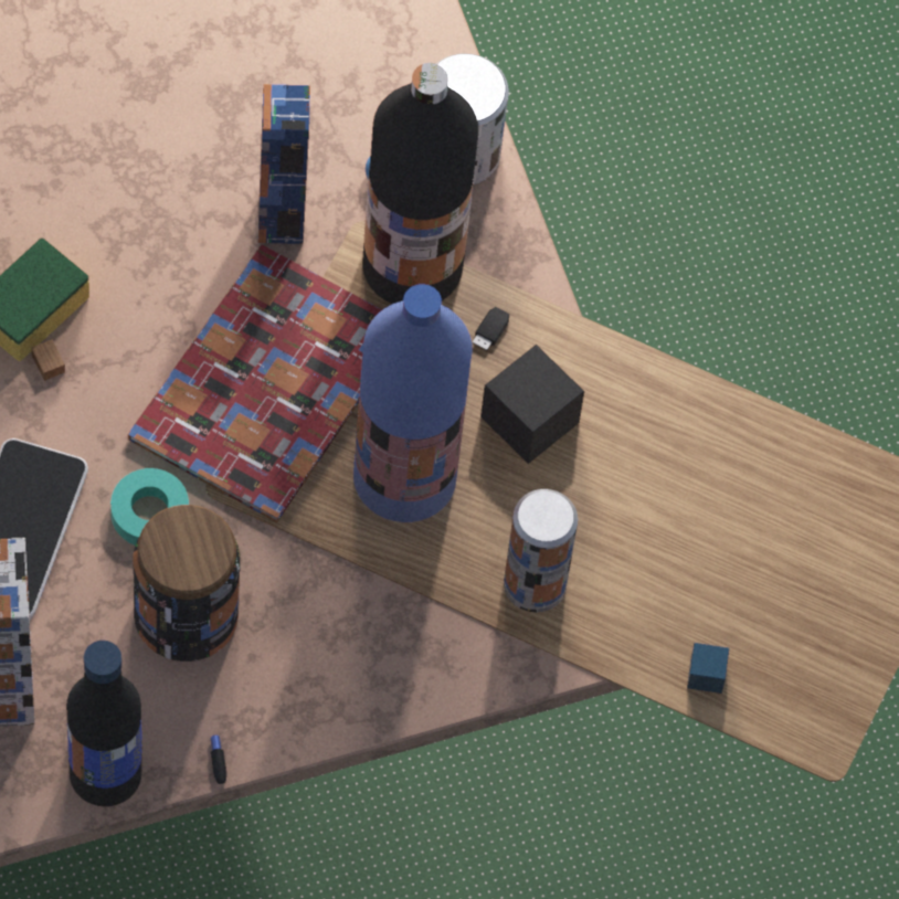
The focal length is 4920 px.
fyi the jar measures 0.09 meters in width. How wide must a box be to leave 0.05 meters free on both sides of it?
0.19 meters

